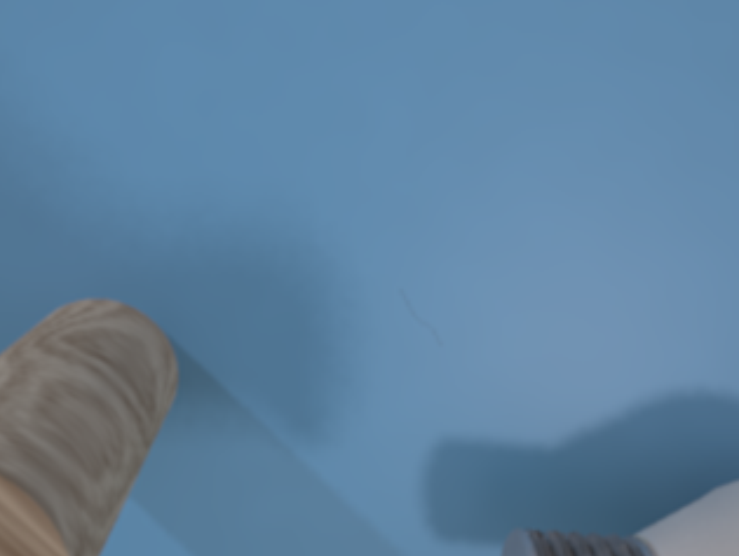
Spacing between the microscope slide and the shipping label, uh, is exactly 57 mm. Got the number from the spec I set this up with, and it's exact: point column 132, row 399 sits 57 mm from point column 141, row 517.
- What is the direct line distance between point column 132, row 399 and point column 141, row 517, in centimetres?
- 5.7 centimetres.
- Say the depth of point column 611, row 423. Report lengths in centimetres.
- About 18.8 centimetres.
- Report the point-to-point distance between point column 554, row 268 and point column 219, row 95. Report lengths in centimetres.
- About 8.1 centimetres.
